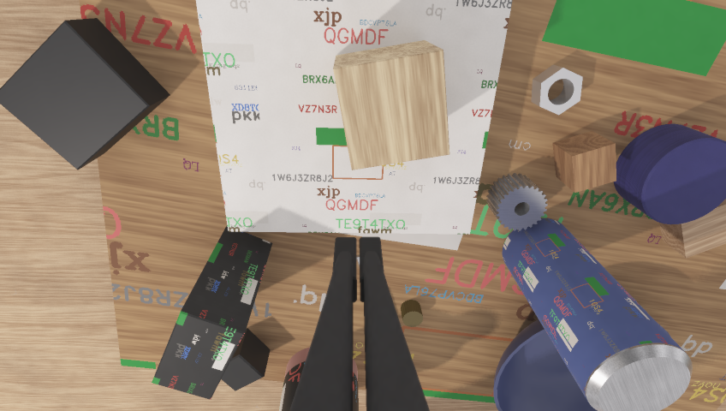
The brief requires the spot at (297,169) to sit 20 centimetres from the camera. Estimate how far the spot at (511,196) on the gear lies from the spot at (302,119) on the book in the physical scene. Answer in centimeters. 15 centimetres.
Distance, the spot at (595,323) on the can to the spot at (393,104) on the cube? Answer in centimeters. 15.8 centimetres.
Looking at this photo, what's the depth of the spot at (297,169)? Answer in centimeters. 24.5 centimetres.
